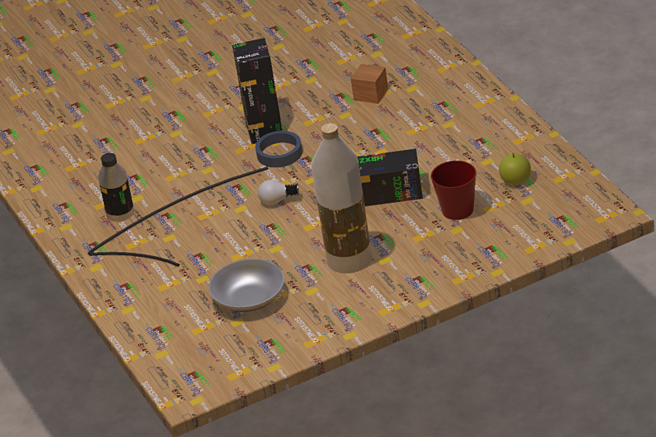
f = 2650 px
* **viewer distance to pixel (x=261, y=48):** 5.3 m.
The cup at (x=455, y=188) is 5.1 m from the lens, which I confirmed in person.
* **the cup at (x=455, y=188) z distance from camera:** 5.1 m.
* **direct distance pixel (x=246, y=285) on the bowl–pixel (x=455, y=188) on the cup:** 0.4 m.
